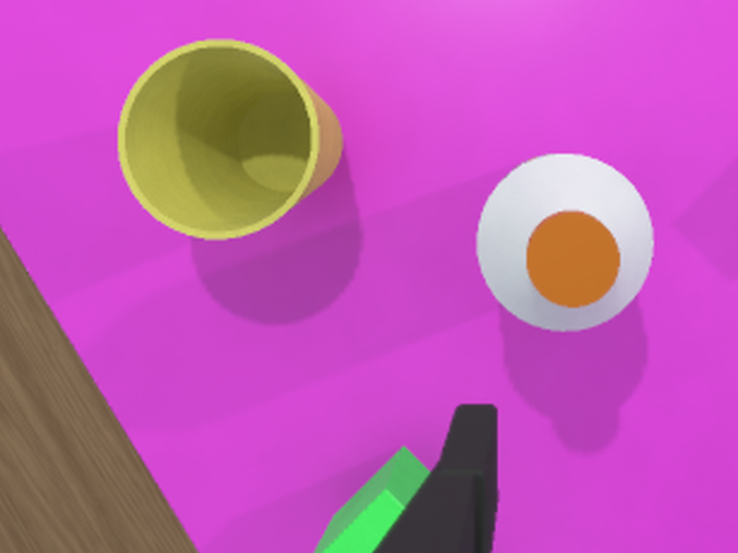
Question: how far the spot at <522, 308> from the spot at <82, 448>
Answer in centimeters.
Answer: 132.9

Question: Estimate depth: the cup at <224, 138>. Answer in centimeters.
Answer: 40.1

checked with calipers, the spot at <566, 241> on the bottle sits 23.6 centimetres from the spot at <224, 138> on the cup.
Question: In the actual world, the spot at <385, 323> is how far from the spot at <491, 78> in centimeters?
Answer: 15

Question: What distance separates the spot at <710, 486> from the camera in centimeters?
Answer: 41.6

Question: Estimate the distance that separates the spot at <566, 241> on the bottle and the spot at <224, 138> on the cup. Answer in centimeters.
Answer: 23.6

